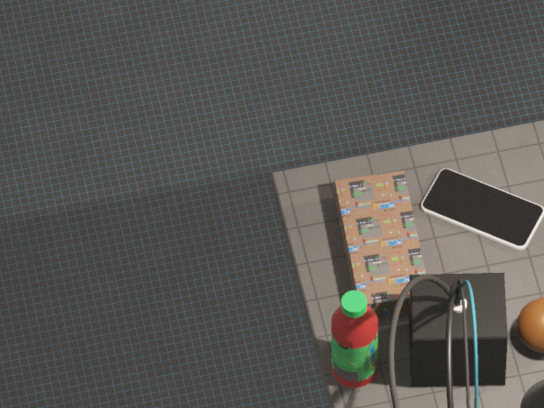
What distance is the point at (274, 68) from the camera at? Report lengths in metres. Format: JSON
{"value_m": 5.95}
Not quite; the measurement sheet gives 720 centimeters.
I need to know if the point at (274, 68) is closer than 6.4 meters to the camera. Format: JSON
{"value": false}
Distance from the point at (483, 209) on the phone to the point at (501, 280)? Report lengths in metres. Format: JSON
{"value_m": 0.24}
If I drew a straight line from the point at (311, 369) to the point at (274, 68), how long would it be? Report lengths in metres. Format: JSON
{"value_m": 0.66}
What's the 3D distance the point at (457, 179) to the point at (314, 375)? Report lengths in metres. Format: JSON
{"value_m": 1.09}
